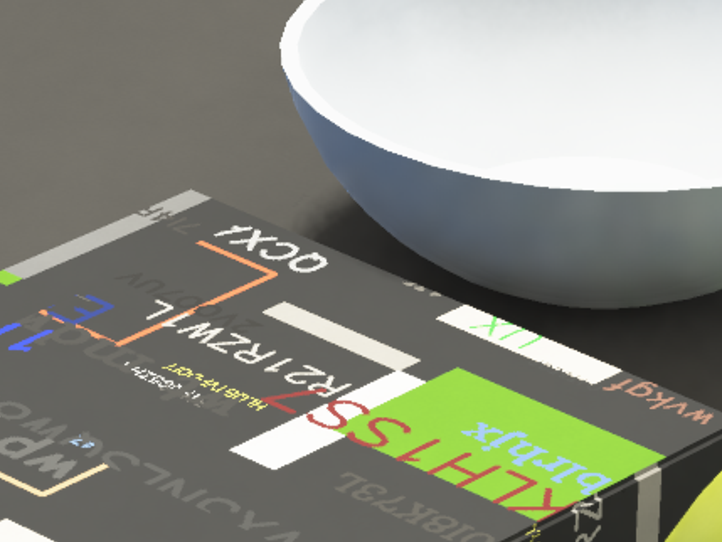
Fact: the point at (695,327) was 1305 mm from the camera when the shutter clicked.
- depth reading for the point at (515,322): 1305 mm
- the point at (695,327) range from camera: 1305 mm
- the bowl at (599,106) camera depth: 1375 mm
